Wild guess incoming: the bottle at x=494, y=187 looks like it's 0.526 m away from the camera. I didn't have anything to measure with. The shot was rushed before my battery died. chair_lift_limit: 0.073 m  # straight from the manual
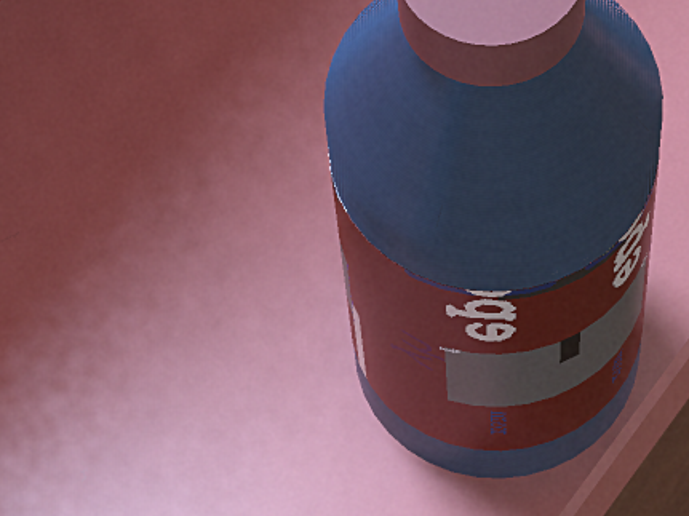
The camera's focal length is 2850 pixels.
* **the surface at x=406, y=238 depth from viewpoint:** 0.476 m
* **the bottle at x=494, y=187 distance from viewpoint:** 0.464 m
